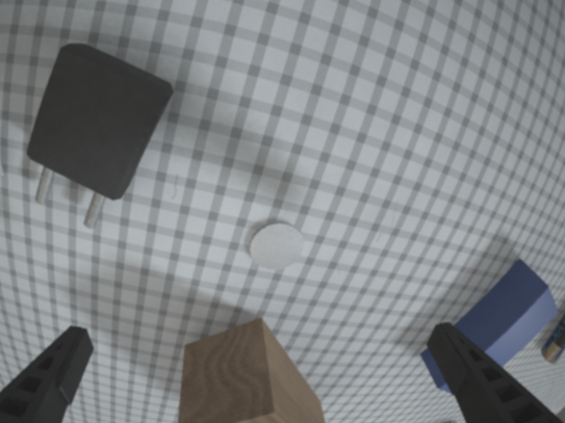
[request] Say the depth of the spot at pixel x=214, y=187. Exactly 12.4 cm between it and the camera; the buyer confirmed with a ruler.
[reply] 12.4 cm
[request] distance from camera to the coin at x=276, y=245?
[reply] 13.8 cm
